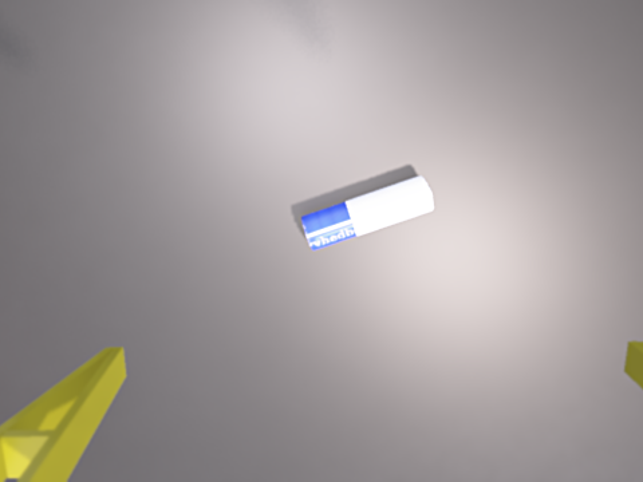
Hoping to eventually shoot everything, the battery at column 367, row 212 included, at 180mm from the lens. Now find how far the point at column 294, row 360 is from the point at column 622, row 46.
~182mm
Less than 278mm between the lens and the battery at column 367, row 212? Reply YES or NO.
YES
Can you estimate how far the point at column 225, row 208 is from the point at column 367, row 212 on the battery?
~57mm
